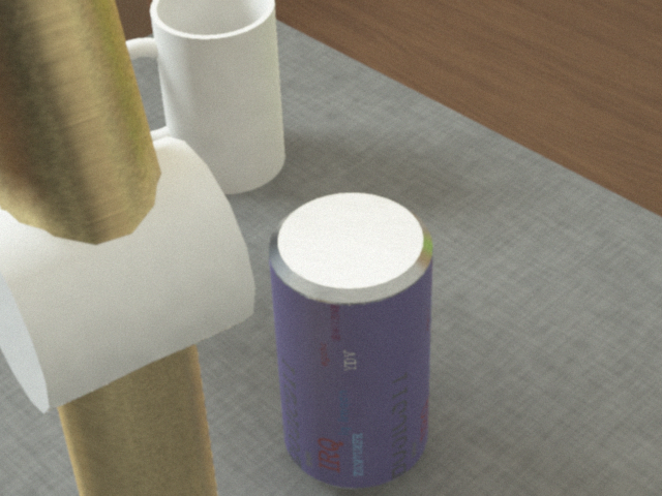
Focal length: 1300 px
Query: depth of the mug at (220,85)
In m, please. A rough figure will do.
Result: 0.69
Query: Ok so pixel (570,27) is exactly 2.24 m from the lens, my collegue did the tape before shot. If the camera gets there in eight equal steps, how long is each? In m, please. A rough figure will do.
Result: 0.28
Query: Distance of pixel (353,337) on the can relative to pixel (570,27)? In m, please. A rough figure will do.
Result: 1.84
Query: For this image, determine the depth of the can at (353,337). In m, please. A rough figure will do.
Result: 0.49
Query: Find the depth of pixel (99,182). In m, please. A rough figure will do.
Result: 0.35
